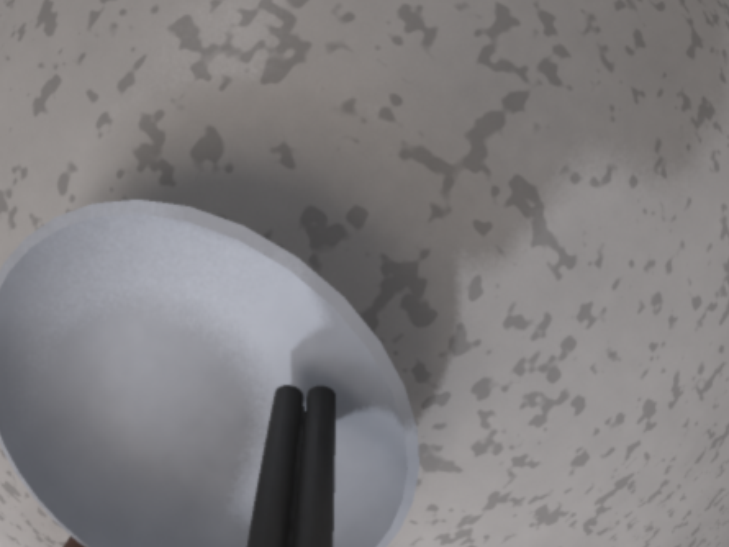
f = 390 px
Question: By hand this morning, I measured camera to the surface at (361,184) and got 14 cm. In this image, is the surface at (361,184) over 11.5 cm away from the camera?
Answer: Yes.

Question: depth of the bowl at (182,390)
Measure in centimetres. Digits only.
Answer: 14.8

